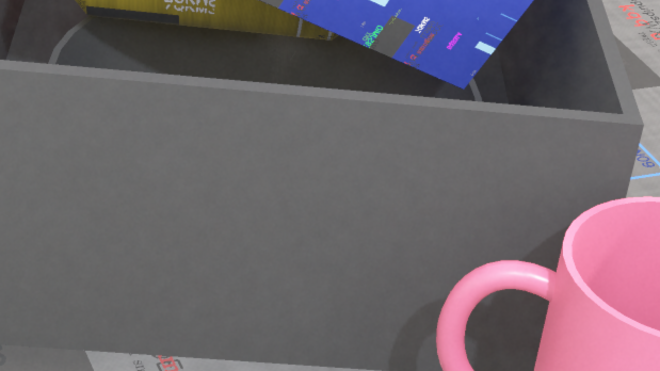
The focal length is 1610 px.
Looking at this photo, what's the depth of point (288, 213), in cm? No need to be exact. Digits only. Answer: 58
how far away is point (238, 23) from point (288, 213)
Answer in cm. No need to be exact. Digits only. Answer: 15
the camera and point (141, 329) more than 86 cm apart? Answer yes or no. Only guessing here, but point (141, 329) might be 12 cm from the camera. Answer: No
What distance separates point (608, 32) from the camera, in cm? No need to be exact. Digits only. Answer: 62
